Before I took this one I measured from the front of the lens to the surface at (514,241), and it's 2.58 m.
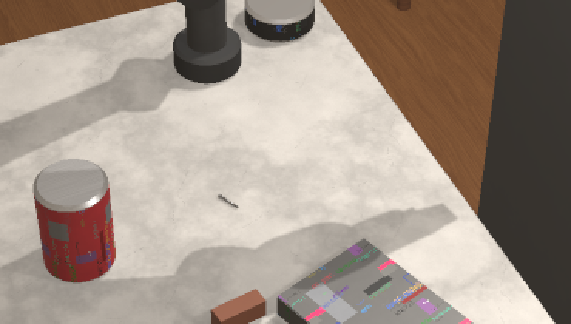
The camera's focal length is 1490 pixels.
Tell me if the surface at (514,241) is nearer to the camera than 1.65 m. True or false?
false
